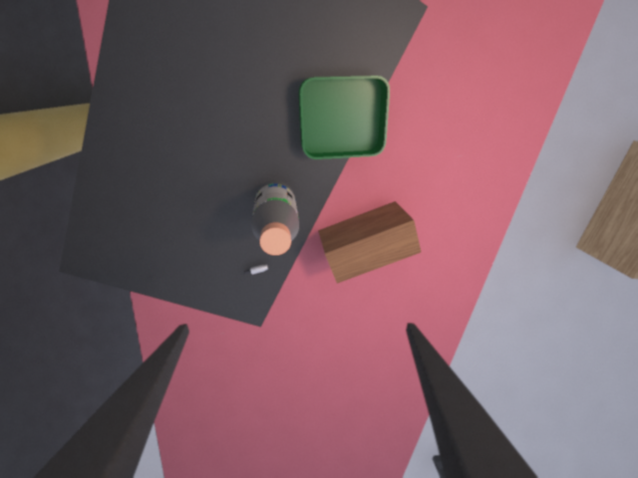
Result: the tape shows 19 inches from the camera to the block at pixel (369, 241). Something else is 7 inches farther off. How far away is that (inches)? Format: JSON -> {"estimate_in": 26}
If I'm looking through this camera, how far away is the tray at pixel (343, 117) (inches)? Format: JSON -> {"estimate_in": 18.6}
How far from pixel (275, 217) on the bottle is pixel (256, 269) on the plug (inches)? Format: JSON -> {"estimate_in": 7.6}
